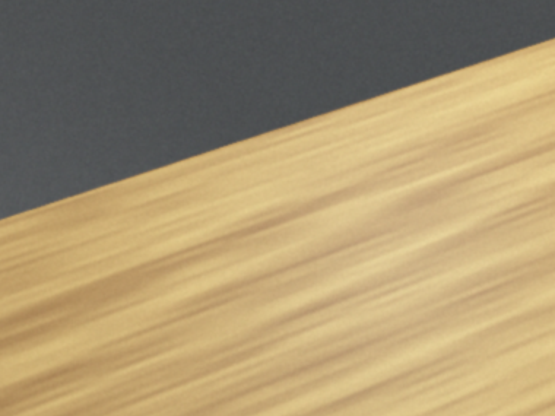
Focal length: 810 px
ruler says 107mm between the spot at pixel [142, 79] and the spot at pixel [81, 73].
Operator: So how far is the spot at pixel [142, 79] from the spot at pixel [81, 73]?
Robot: 107mm
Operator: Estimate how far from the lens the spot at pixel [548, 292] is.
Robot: About 316mm
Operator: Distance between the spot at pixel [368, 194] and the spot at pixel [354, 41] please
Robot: About 1189mm
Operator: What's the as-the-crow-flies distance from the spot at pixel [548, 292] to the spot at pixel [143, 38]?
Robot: About 1217mm
